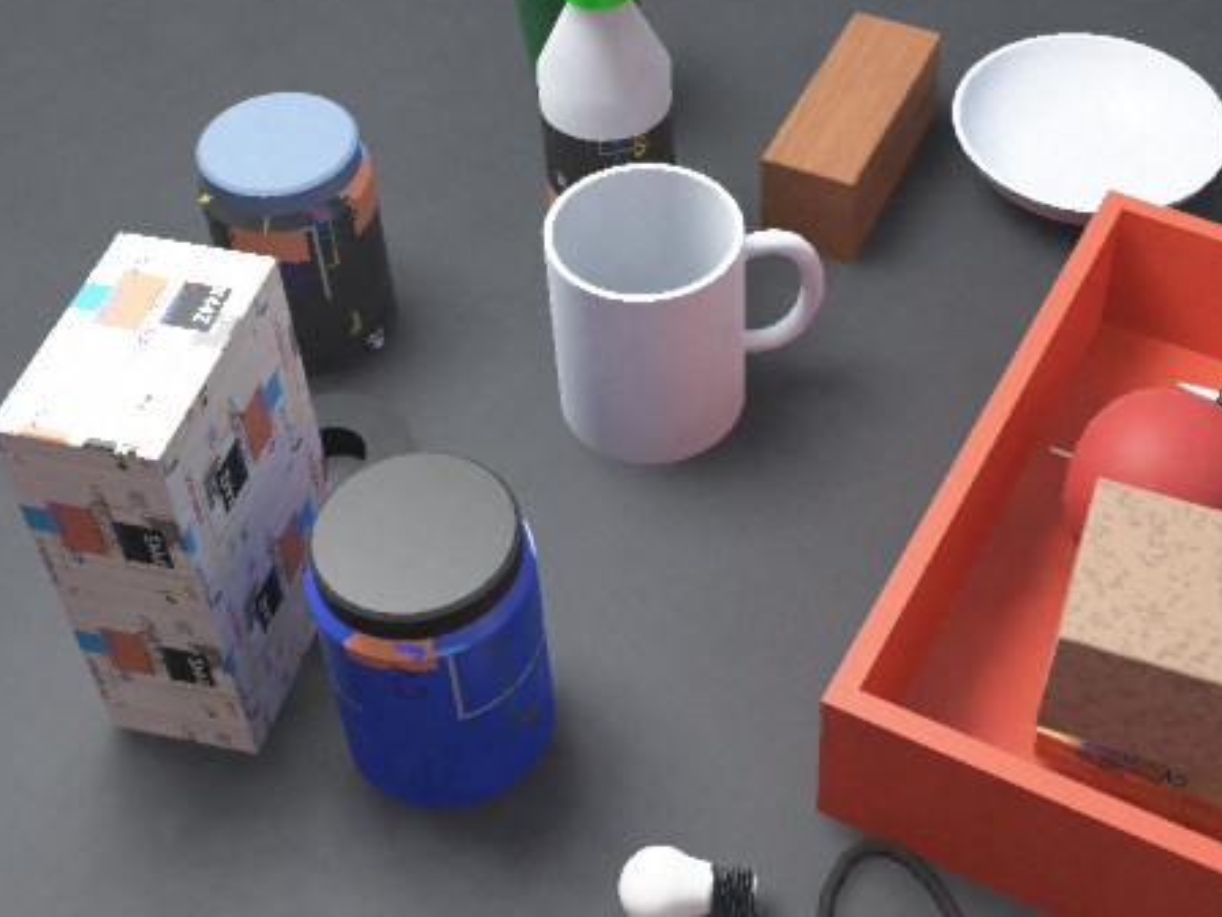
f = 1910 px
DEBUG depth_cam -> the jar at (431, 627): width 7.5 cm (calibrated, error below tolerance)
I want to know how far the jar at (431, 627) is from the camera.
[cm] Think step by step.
Real size ≈ 7.5 cm (your figure)
Edge pixels: (322, 648), (539, 612)
Size in the image = √((539 − 322)² + (648 − 612)²) = 220 px
Depth = focal length × real size / size in the image = 1910 × 7.5 / 220 = 65.1 cm
